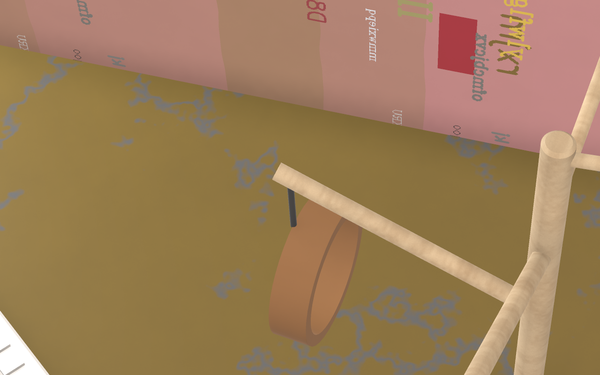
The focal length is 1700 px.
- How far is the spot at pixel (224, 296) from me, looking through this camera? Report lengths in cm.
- 121.5 centimetres
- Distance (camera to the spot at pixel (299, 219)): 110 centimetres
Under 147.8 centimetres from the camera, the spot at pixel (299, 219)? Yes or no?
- yes
